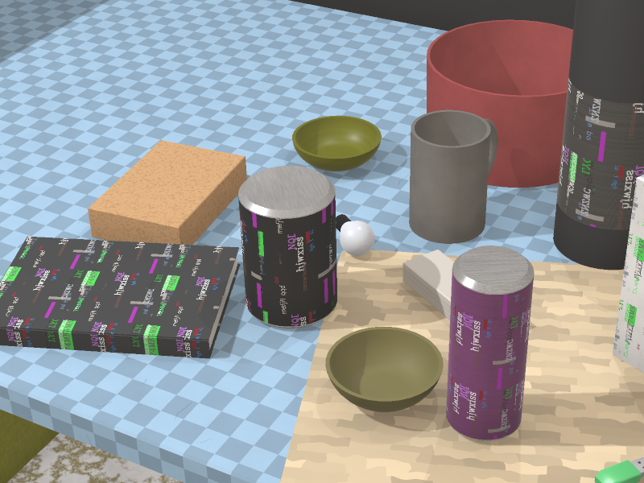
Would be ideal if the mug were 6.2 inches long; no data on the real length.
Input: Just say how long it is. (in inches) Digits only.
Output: 4.5
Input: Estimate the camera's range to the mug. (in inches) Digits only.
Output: 40.3
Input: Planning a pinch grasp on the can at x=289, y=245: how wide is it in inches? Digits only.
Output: 2.8
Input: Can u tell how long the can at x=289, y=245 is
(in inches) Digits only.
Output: 5
